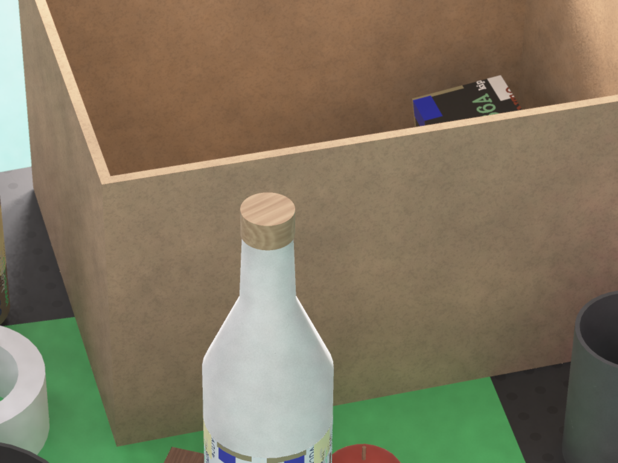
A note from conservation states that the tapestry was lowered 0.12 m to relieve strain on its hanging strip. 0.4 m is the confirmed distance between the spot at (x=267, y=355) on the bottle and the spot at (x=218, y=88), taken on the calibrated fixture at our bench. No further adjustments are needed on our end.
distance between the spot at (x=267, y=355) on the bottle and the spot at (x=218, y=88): 0.4 m
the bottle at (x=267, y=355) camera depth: 1.03 m
